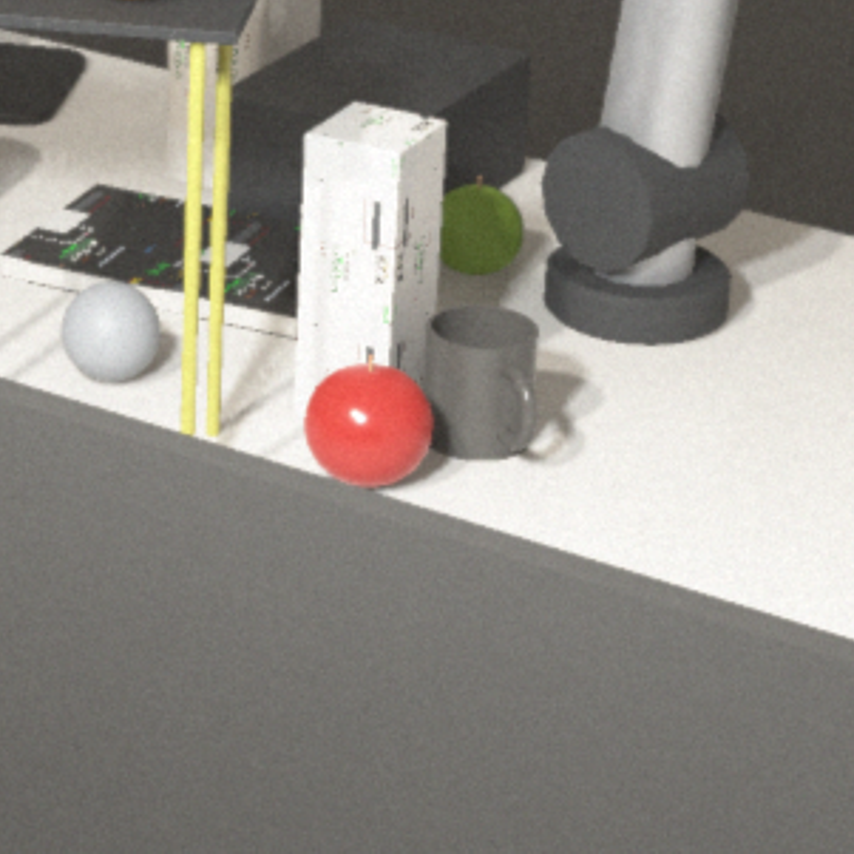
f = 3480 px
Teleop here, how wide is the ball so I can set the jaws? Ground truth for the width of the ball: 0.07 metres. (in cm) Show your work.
Physical size ≈ 7.0 cm, as given
There's nothing to calculate: the width is 7.0 cm.
